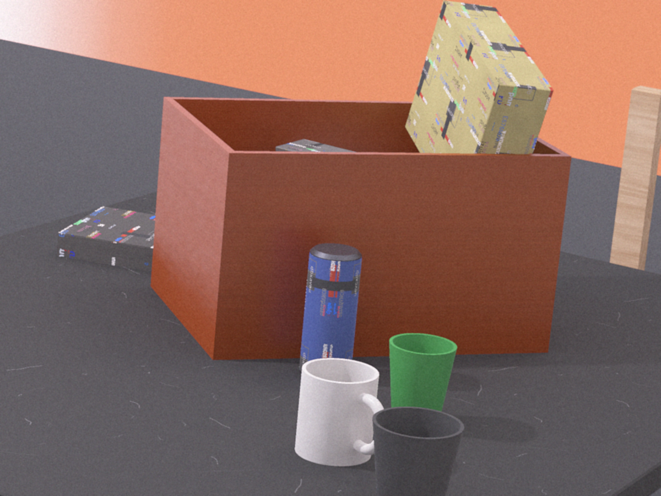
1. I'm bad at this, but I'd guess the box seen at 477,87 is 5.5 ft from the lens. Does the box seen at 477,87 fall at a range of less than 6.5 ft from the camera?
Nope.
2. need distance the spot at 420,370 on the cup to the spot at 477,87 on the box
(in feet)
1.2 ft.
